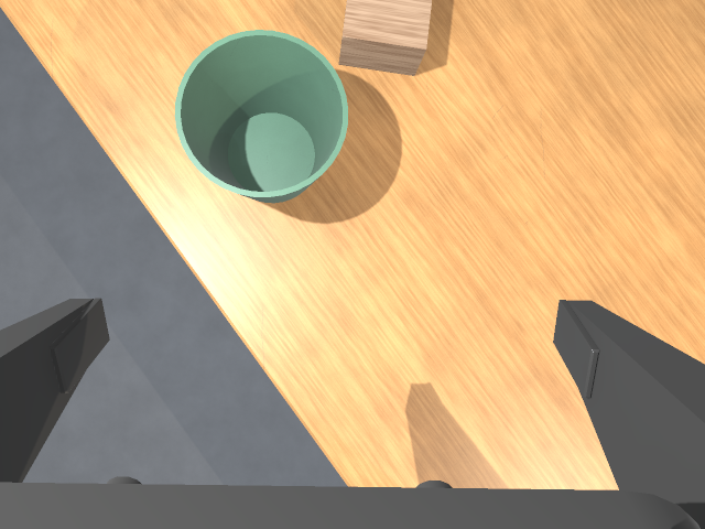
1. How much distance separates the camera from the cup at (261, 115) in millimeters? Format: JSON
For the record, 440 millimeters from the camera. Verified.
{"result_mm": 440}
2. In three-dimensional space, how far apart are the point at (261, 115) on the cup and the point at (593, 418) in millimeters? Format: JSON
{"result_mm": 360}
